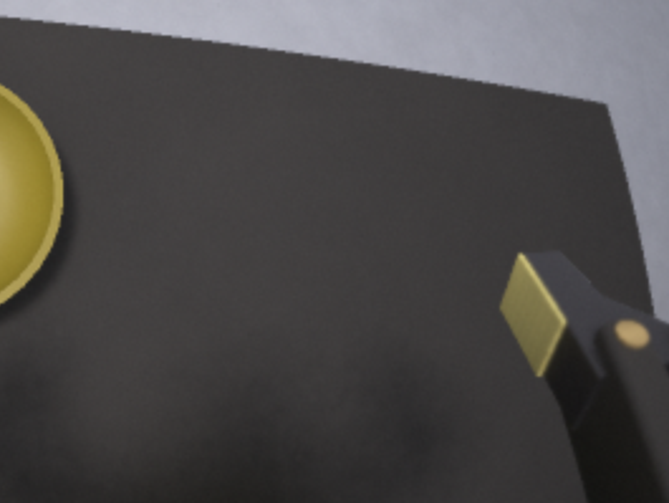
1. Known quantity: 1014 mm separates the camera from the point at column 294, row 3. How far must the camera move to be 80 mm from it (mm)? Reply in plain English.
That would be 934 mm.
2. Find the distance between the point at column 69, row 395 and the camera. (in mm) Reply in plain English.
In camera coordinates, the point at column 69, row 395 has a depth of 181 mm.
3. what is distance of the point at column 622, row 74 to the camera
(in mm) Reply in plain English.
The distance from the camera to the point at column 622, row 74 is 1437 mm.
